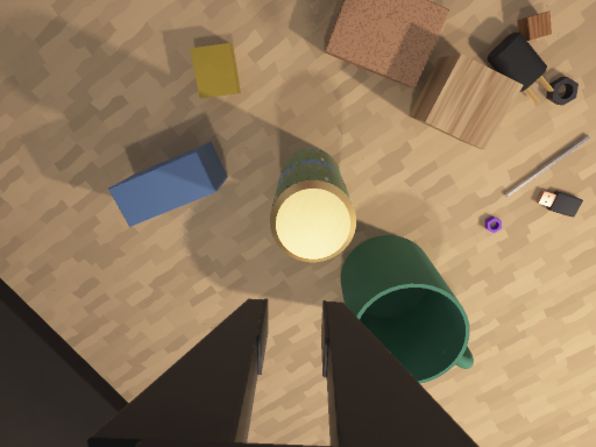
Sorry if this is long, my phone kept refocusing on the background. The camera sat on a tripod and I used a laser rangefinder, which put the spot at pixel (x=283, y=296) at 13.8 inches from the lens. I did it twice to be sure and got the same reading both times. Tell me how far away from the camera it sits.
13.8 inches
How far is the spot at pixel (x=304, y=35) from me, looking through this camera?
11.3 inches
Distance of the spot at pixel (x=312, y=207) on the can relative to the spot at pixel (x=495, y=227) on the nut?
7.3 inches
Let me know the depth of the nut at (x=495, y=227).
12.8 inches
